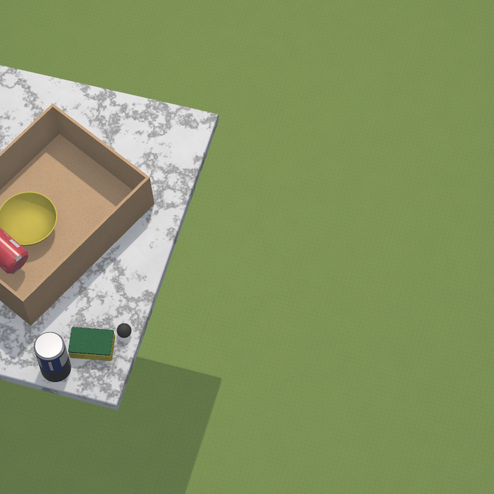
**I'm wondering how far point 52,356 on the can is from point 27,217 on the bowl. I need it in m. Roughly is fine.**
0.4 m

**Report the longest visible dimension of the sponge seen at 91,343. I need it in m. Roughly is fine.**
0.1 m

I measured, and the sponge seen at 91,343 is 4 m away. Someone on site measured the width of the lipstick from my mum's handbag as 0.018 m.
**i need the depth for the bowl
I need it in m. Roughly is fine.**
4.2 m

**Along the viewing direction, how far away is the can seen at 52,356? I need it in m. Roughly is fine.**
3.9 m

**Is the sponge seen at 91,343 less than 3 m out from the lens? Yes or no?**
no

